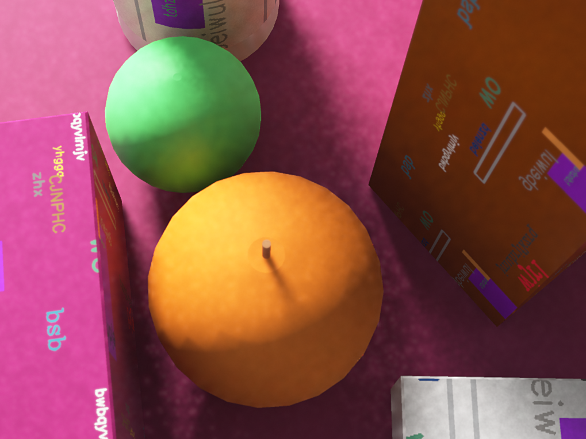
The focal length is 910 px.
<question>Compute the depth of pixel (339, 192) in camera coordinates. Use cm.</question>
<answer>35.4 centimetres</answer>
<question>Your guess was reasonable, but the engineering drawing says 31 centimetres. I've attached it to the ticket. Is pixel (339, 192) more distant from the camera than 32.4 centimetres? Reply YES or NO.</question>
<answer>NO</answer>
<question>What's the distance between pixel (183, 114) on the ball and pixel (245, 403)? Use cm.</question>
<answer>8.5 centimetres</answer>
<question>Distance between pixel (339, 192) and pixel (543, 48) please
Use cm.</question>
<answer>13.5 centimetres</answer>
